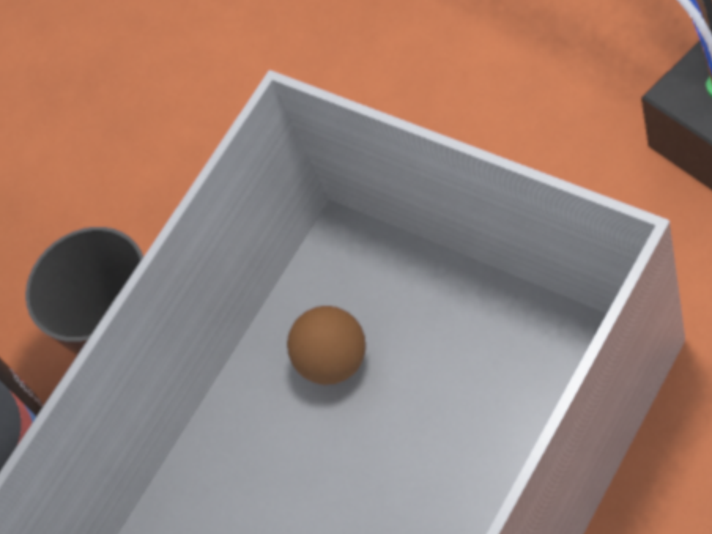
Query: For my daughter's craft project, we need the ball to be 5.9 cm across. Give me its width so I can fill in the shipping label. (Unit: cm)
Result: 5.5
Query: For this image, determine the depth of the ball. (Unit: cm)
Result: 114.7
